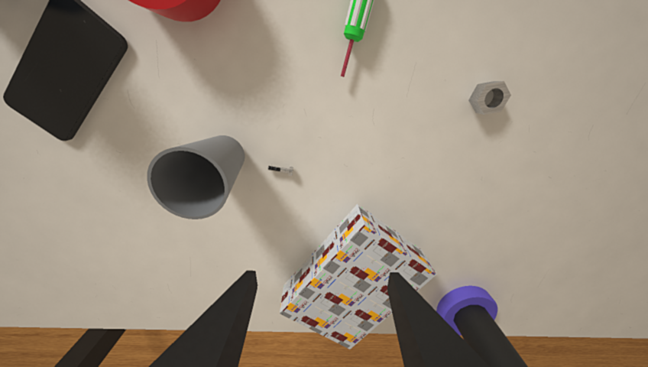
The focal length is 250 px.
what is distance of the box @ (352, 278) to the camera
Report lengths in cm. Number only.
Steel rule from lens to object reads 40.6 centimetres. 40.6
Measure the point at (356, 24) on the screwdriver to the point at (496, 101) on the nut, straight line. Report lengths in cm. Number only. 23
